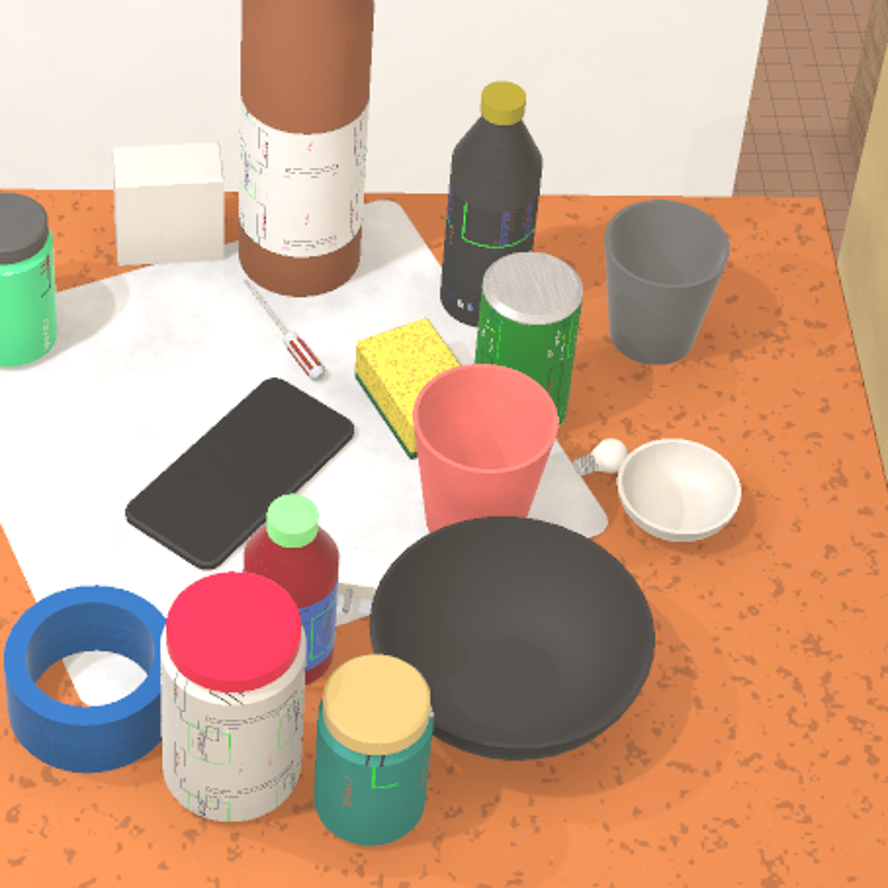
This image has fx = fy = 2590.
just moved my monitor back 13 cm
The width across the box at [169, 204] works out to 8 cm.
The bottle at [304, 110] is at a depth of 172 cm.
